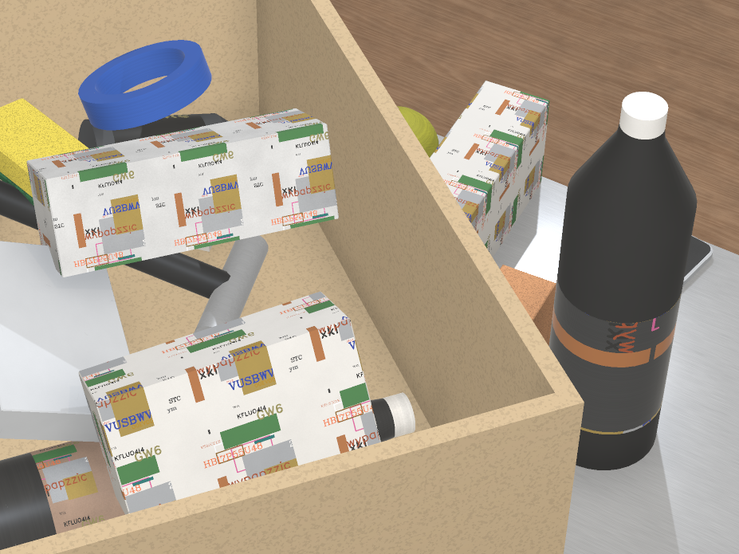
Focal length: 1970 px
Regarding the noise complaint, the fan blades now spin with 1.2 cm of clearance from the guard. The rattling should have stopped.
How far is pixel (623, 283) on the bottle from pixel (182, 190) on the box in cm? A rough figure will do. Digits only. 31
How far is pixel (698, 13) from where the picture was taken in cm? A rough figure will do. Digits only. 344
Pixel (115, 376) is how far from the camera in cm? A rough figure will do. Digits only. 128
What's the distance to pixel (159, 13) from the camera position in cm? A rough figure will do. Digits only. 163
